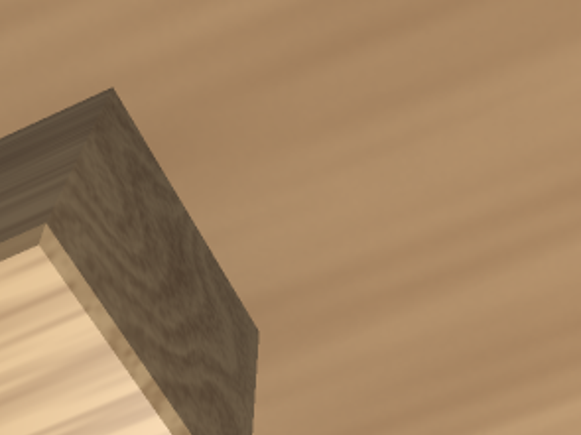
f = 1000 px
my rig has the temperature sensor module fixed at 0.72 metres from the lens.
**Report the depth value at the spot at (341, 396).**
Around 0.096 metres.

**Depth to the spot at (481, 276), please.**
Around 0.09 metres.

